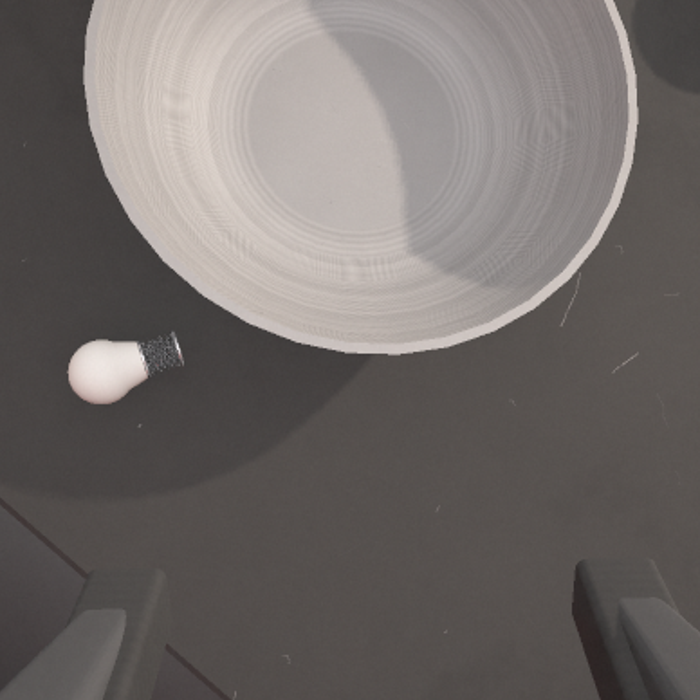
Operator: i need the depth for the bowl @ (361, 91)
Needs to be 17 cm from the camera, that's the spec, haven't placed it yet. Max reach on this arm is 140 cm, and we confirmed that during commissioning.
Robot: 31.6 cm
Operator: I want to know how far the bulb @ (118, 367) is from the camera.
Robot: 27.6 cm
